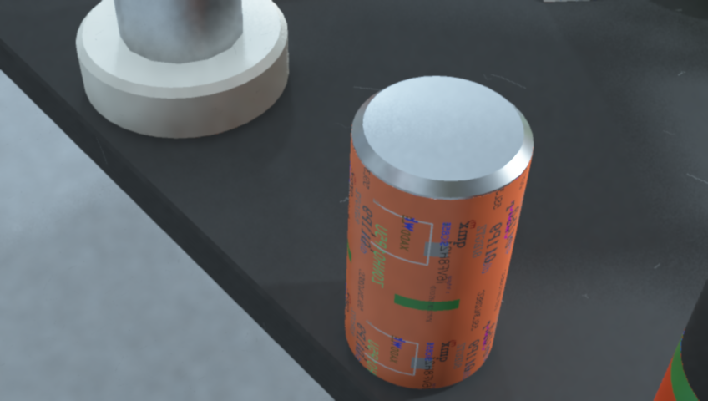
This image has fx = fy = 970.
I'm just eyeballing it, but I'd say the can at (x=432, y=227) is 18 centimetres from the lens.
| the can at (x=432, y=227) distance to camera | 34 centimetres. |
